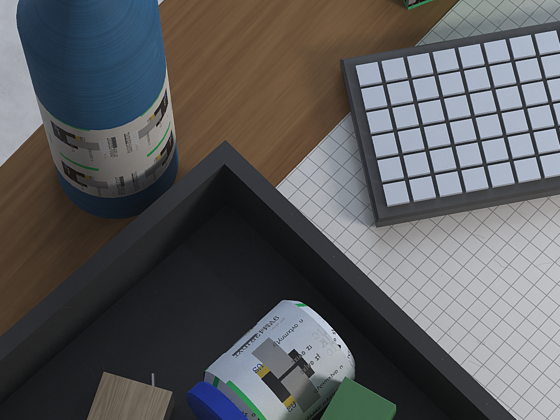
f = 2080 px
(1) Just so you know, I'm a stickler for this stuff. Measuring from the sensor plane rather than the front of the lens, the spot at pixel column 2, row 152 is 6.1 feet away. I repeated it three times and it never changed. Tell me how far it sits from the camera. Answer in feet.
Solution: 6.1 feet
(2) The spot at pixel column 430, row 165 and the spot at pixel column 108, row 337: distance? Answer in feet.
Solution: approx. 0.6 feet
